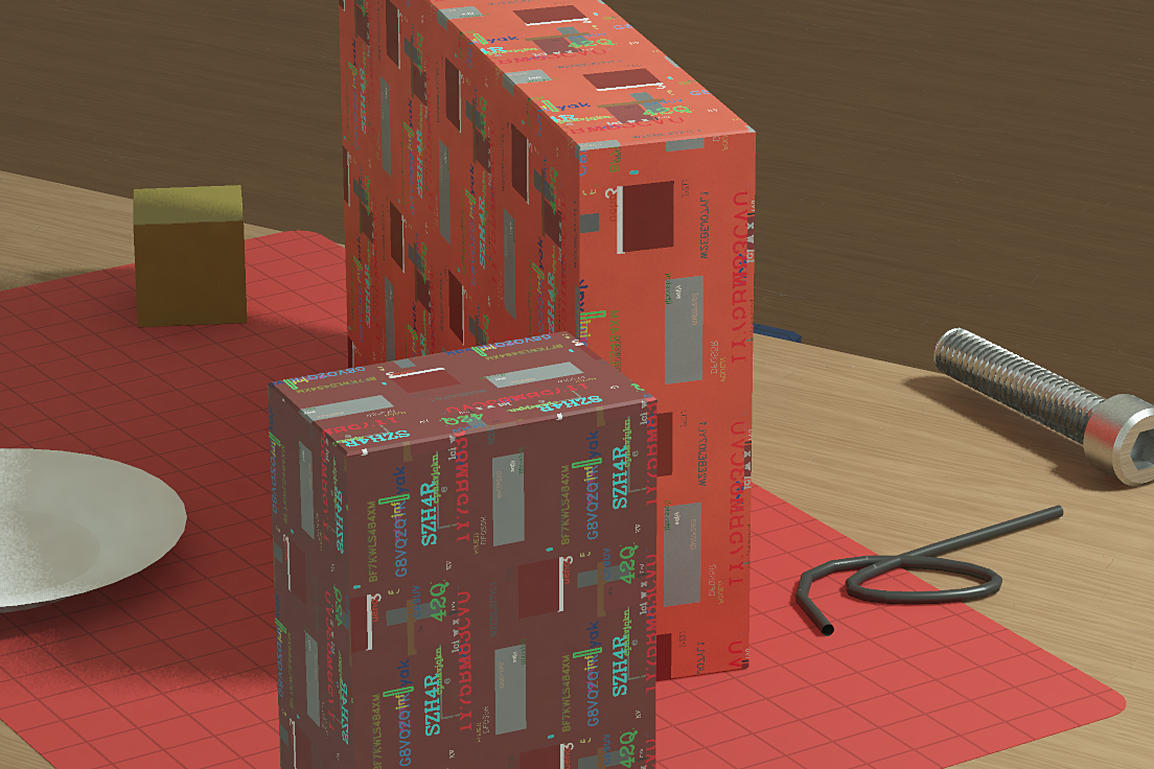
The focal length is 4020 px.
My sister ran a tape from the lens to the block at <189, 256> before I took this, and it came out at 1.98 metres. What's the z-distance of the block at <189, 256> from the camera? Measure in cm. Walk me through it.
Distance from the camera ≈ 198.0 cm (given)
Answer: 198.0 cm
